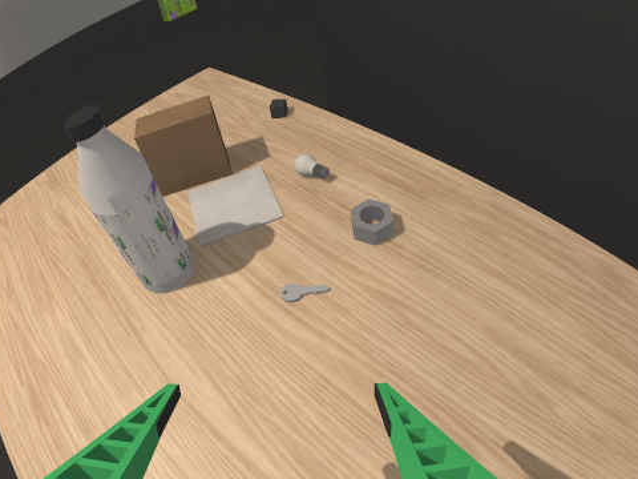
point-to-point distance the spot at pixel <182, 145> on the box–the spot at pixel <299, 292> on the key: 9 inches
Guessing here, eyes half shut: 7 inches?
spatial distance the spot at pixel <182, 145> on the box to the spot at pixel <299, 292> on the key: 9 inches
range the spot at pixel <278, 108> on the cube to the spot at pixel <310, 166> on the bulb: 6 inches
